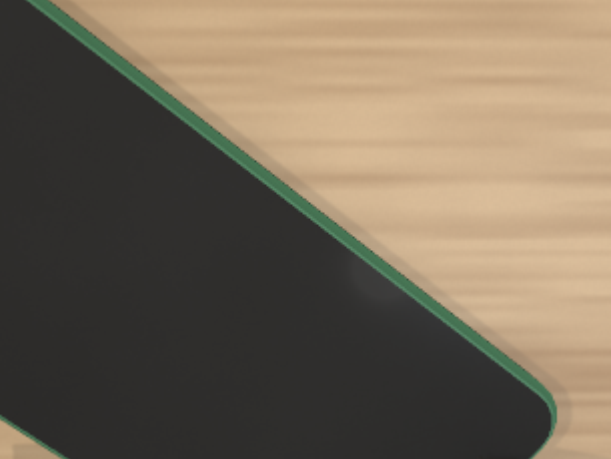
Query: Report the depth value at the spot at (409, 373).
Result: 10.7 cm
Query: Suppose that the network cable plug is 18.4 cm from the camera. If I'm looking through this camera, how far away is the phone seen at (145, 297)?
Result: 9.6 cm
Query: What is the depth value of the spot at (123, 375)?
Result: 9.9 cm
